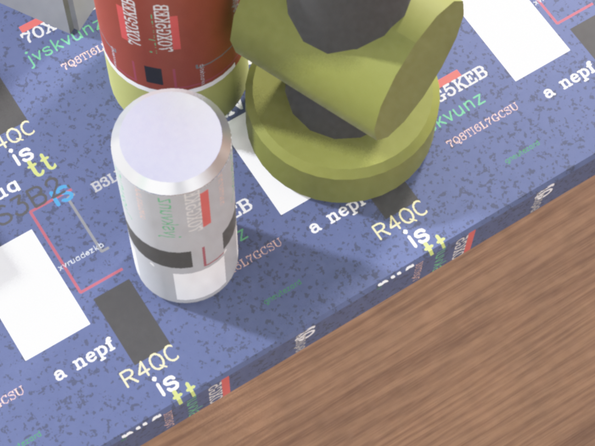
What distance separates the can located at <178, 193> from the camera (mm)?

~665 millimetres

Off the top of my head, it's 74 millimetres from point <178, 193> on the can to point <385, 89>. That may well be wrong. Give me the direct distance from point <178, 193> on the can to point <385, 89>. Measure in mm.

~110 millimetres

